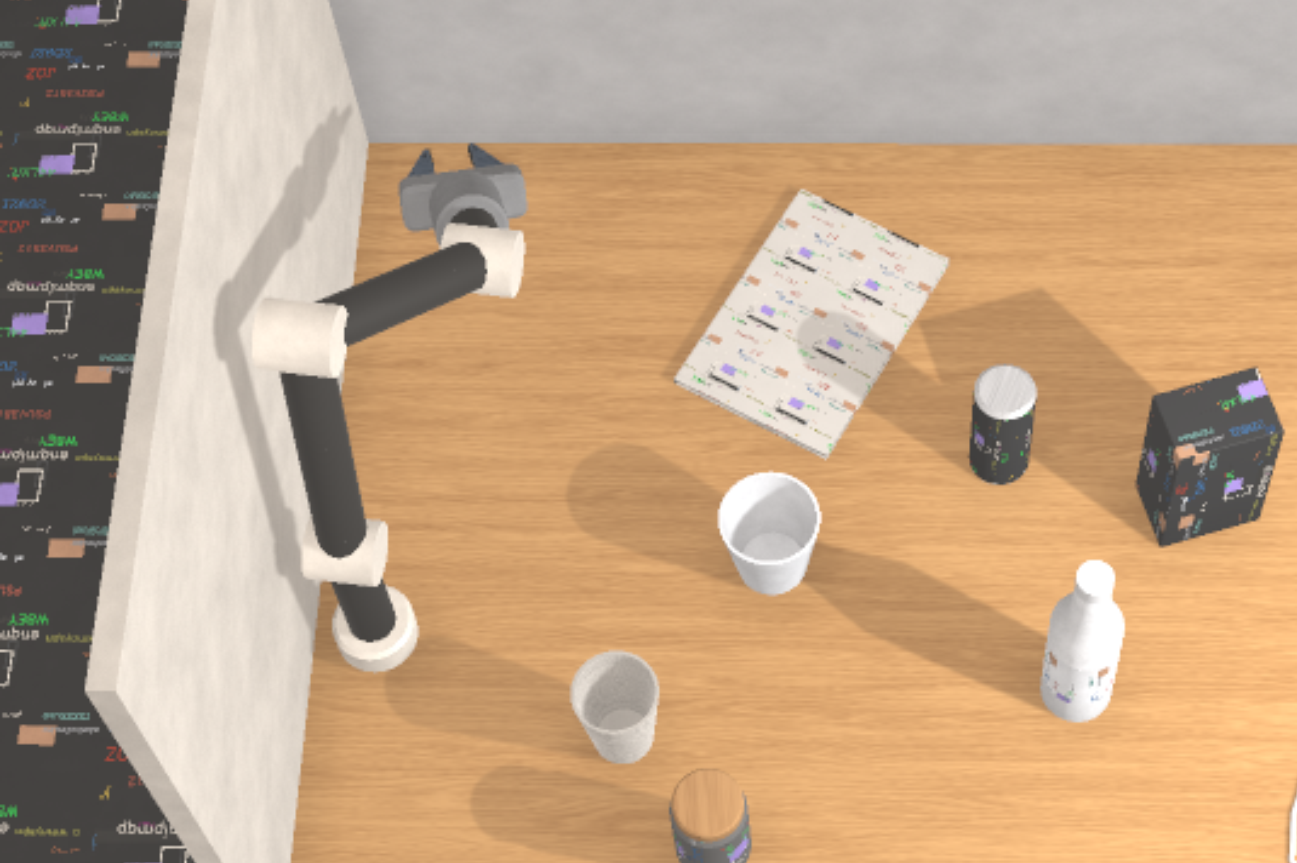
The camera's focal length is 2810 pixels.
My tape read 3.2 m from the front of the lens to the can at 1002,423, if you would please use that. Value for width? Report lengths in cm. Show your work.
Depth ≈ 320.0 cm (from the question)
Endpoints: (973, 420), (1031, 427)
Apparent span = sqrt((1031 - 973)^2 + (427 - 420)^2) = 58 px
Actual span = depth * apparent span / focal length = 320.0 * 58 / 2810 = 6.6 cm
